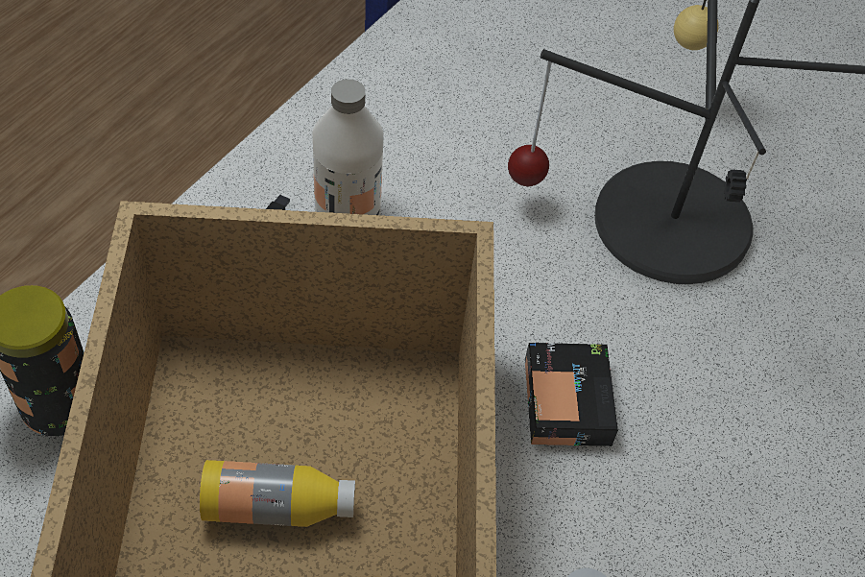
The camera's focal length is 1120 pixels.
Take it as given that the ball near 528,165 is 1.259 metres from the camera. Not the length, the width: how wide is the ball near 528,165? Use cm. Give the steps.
Depth = 125.9 cm (from the question)
Edge pixels: (508, 165), (548, 165)
Apparent span = 548 − 508 = 40 px
Physical span = depth × apparent span ÷ focal length = 125.9 × 40 ÷ 1120 = 4.5 cm
